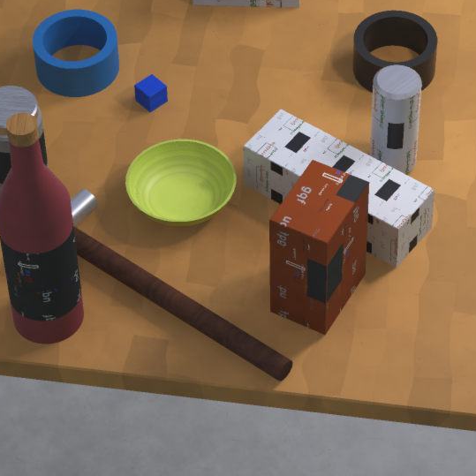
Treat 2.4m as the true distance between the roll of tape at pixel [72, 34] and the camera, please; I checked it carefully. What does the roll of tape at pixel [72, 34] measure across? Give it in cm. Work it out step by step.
Distance from the camera ≈ 240.0 cm (from the question)
Edge pixels: (34, 57), (117, 49)
Apparent span = √((117 - 34)² + (57 - 49)²) = 83 px
Focal length ≈ 2050 px
Actual span = distance from the camera · apparent span / focal length = 240.0 · 83 / 2050 = 9.7 cm
